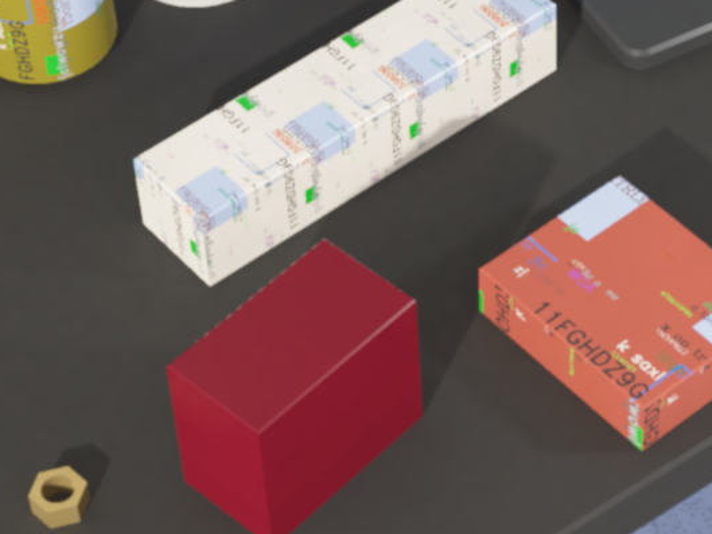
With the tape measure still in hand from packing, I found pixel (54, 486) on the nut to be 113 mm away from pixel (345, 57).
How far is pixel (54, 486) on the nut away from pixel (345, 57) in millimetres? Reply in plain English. It comes to 113 mm.
